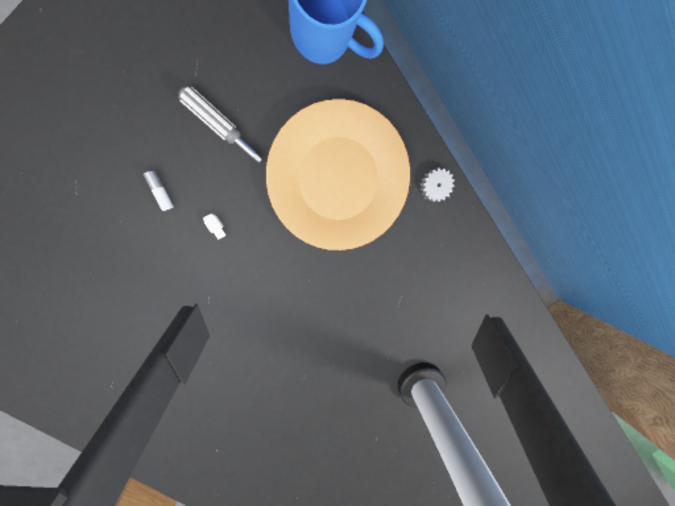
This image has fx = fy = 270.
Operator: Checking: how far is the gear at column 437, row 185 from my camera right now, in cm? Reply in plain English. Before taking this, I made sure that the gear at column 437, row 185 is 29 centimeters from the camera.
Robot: Using the given value, 29 cm.
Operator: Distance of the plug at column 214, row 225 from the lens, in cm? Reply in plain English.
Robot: 27.3 cm from the camera.
